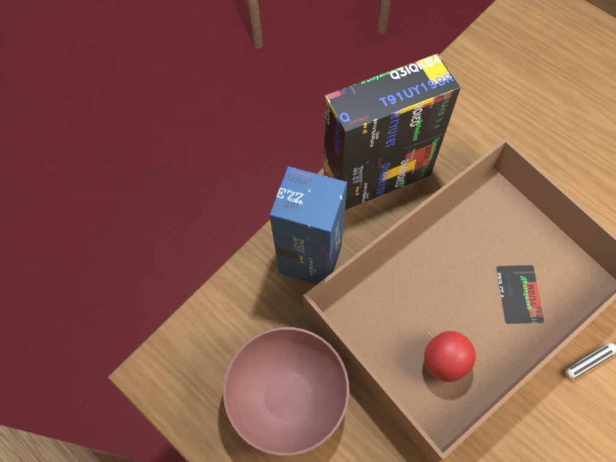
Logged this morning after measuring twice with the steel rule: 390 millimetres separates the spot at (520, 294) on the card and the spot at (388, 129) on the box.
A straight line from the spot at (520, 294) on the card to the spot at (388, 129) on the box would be 390 millimetres long.
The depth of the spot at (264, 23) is 2358 millimetres.
